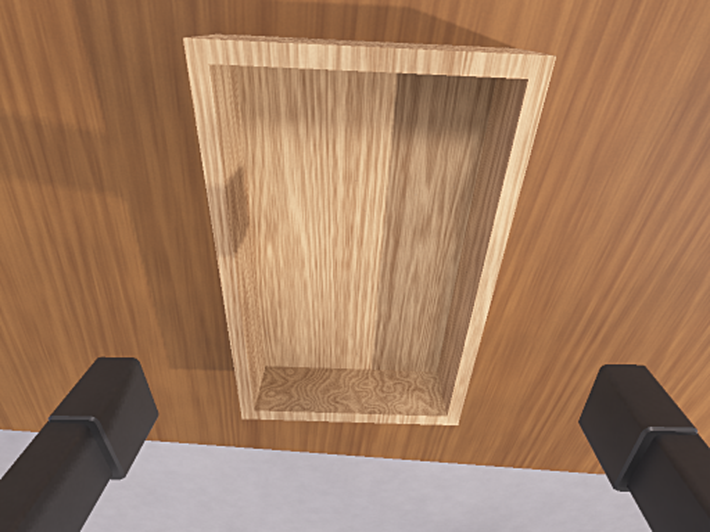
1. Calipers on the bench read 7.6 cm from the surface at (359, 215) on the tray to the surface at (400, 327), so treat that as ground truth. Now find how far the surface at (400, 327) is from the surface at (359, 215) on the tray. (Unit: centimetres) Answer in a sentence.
It comes to 7.6 cm.
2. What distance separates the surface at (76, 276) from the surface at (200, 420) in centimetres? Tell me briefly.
Straight line: 13 cm.
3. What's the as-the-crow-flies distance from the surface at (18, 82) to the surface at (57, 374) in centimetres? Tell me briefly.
18.3 cm
